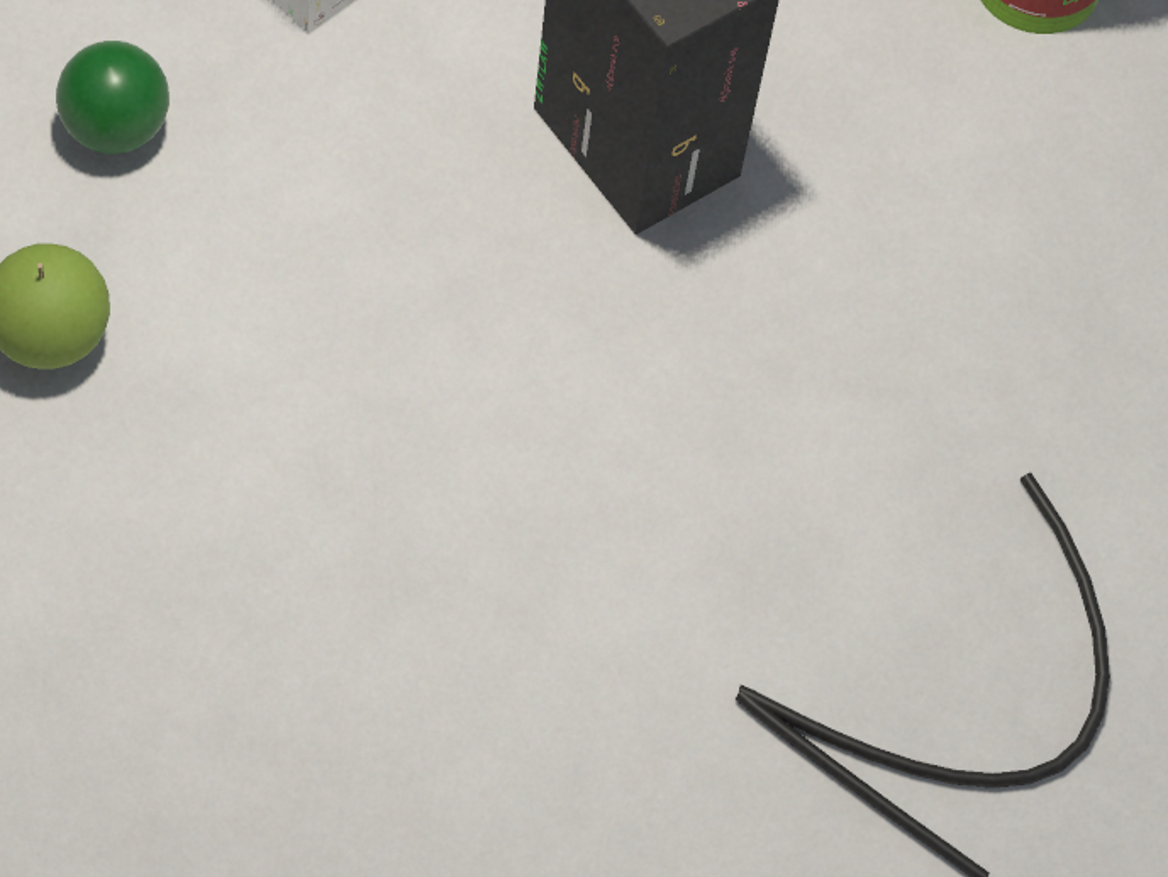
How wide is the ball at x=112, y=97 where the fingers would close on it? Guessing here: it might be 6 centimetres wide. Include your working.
Depth: about 148.5 cm
Edges: (56, 97), (168, 97)
Size in the image = 168 - 56 = 112 px
Focal length: about 3000 px
Actual size = depth * size in the image / focal length = 148.5 * 112 / 3000 = 5.5 cm
